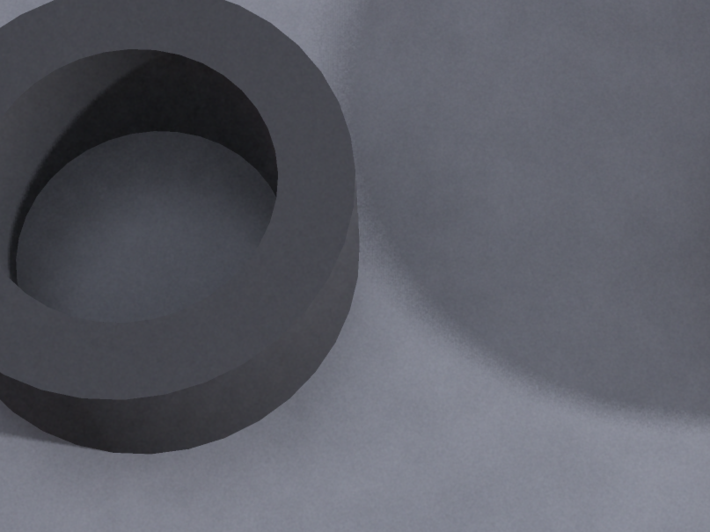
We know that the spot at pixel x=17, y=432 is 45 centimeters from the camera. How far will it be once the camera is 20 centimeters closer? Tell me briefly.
It works out to 25 centimeters.
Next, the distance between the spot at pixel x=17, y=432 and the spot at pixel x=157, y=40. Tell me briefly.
It comes to 11 centimeters.
